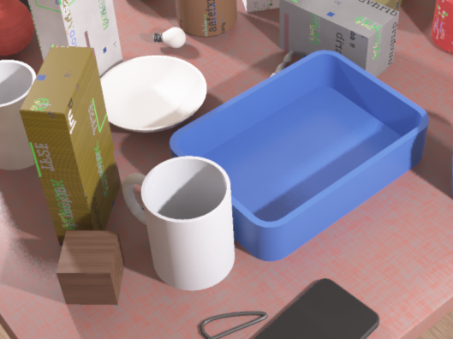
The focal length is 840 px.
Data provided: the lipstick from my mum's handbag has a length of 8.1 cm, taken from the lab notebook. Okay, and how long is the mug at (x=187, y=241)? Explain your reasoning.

Distance ≈ 77.3 cm
Opposite edges: (166, 161), (212, 285)
Size in the image = √((212 − 166)² + (285 − 161)²) = 132 px
Physical size = distance × size in the image ÷ focal length = 77.3 × 132 ÷ 840 = 12.1 cm
